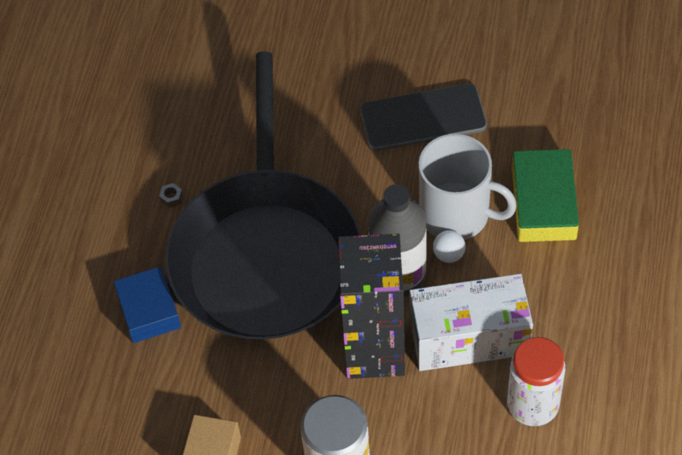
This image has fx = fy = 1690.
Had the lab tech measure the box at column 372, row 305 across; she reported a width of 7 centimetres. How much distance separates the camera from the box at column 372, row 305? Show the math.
Real span ~ 7.0 cm (as stated)
Edge pixels: (341, 307), (403, 304)
Apparent span = sqrt((403 - 341)**2 + (307 - 304)**2) = 62 px
Depth = focal length * real span / apparent span = 1690 * 7.0 / 62 = 190.8 cm
